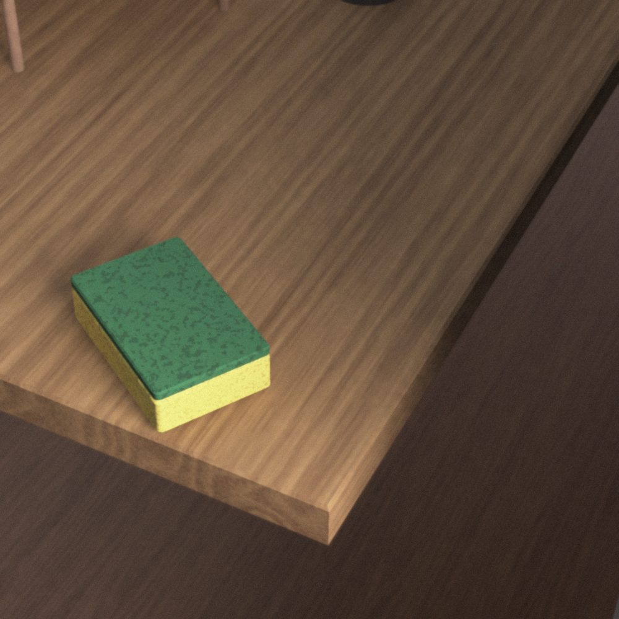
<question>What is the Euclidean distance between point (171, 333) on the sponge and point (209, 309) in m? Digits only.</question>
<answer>0.026</answer>
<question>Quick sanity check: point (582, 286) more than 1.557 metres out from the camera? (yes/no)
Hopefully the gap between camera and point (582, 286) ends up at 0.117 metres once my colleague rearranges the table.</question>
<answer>Yes</answer>
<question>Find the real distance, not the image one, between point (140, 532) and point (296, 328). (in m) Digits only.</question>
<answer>0.972</answer>
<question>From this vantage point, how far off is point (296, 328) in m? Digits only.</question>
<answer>0.82</answer>
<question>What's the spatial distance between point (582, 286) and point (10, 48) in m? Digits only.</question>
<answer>1.213</answer>
